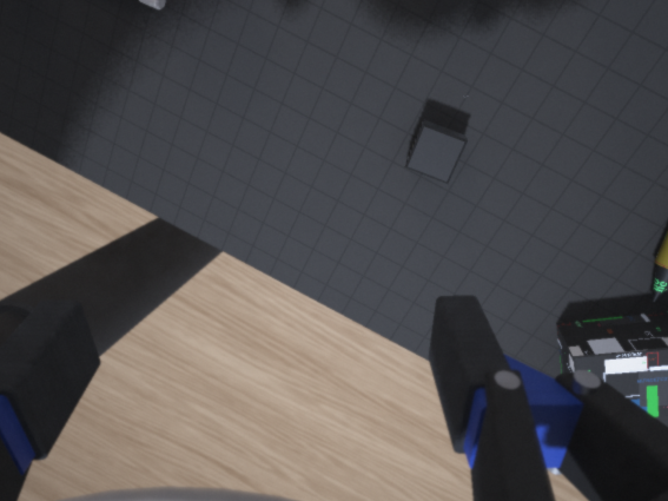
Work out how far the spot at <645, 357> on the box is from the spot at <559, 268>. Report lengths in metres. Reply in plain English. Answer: Around 0.067 meters, point to point.
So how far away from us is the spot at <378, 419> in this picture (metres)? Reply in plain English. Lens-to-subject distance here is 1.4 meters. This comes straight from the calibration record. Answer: According to the information above, 1.4 meters.
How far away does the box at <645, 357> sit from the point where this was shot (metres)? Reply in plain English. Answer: It's 0.273 meters away.
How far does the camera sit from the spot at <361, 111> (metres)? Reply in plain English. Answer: 0.295 meters.
